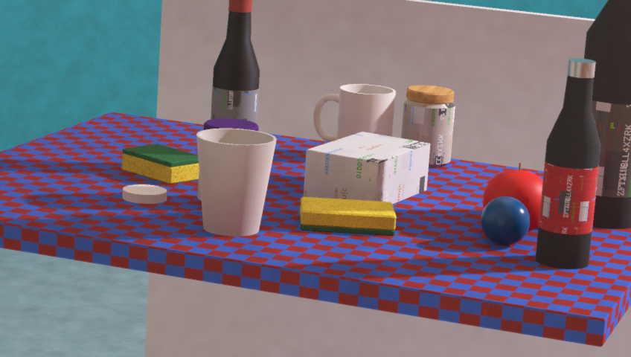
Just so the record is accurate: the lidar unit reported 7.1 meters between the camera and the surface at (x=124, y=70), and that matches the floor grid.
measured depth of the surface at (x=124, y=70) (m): 7.1
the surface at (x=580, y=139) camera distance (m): 2.59
